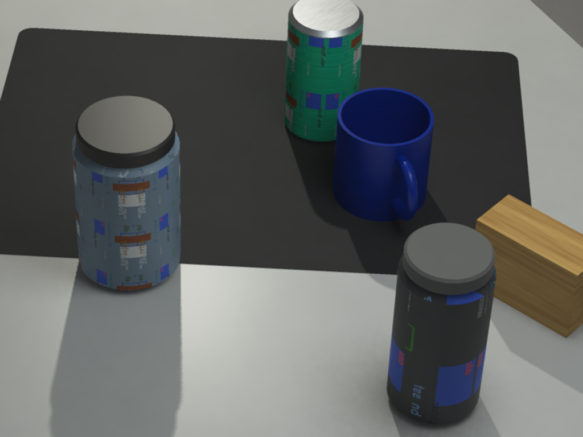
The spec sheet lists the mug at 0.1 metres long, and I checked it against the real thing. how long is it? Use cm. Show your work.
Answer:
True size ≈ 10.0 cm (from the question)
So the length is 10.0 cm.
